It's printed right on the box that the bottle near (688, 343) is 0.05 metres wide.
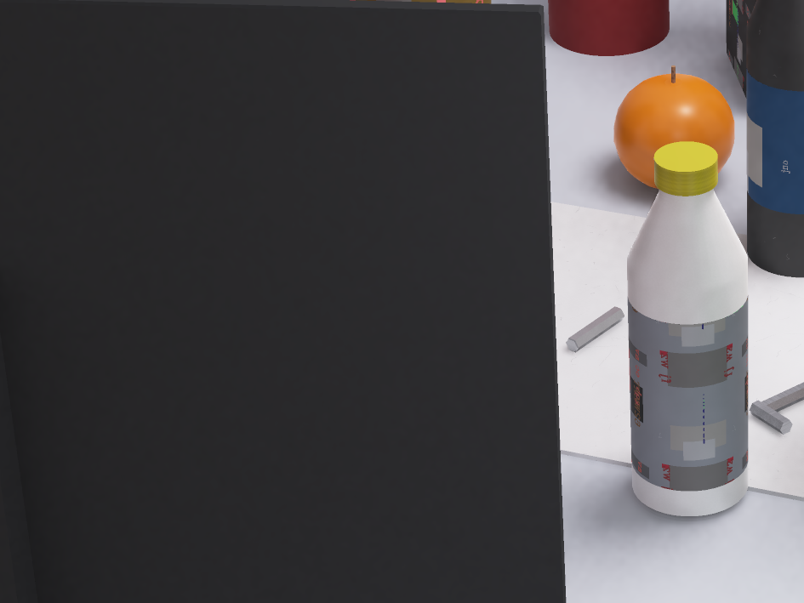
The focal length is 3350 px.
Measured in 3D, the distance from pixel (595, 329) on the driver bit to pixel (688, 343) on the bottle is 0.17 metres.
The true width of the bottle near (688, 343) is 0.05 metres.
